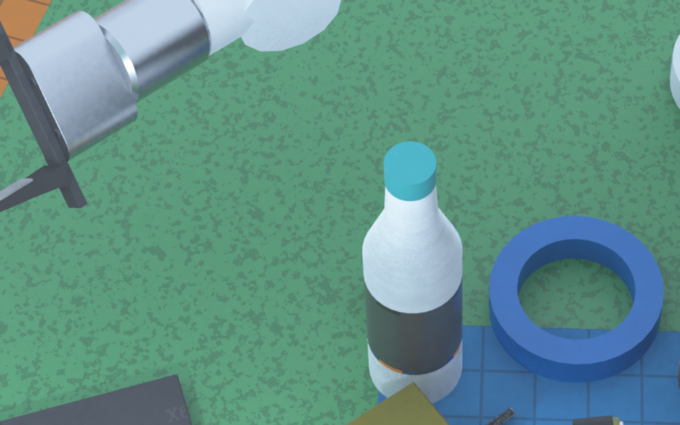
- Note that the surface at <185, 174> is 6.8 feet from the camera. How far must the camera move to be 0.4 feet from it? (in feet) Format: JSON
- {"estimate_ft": 6.4}
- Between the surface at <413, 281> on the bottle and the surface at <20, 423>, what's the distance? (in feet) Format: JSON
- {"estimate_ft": 1.1}
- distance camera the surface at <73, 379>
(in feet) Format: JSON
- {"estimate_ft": 6.5}
